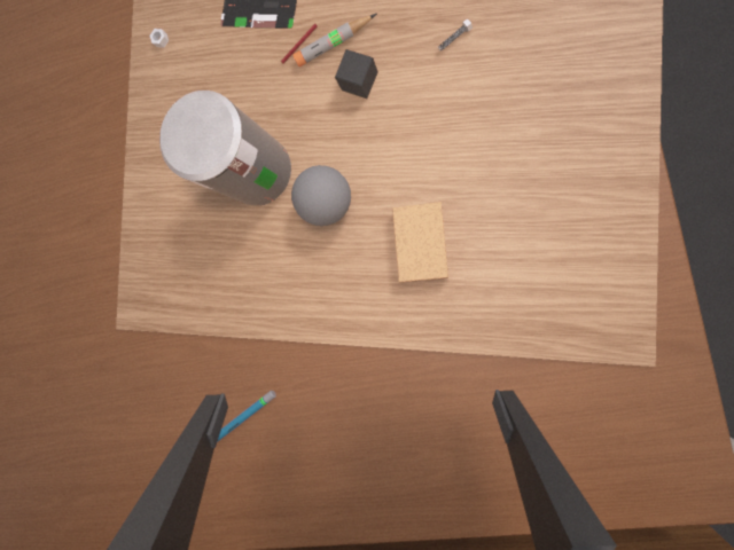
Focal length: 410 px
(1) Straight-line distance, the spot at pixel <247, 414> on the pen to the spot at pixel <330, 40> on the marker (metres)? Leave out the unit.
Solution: 0.389
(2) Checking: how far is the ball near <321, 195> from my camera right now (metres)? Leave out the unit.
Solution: 0.359
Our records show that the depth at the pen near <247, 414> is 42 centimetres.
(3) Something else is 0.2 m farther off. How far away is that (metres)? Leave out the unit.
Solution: 0.62
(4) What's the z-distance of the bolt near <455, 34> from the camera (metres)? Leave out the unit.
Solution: 0.387
